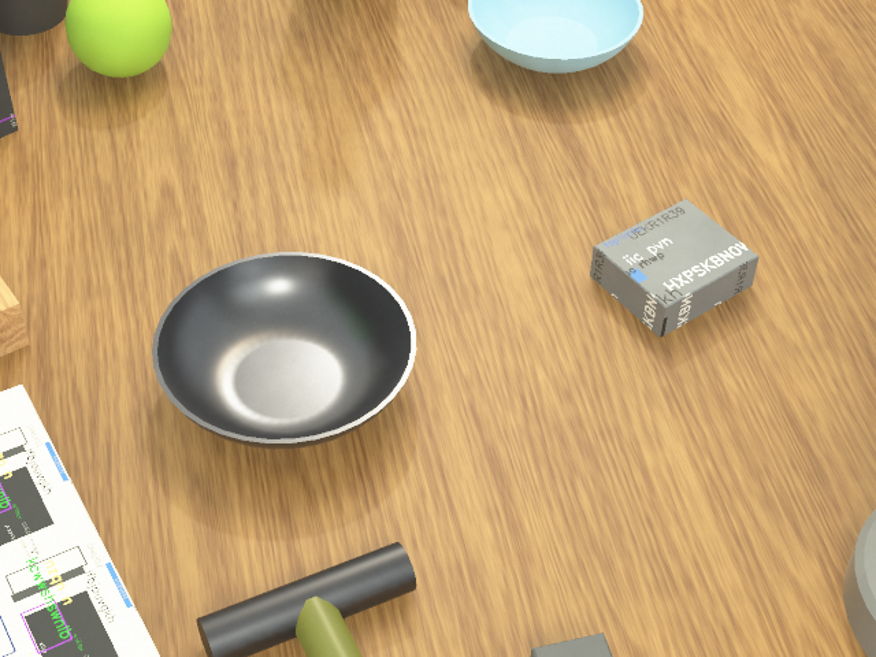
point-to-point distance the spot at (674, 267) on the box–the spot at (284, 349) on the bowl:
24.4 centimetres.
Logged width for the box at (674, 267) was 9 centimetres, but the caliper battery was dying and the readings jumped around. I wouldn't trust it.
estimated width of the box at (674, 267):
8.3 centimetres.
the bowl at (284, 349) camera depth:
90.3 centimetres.
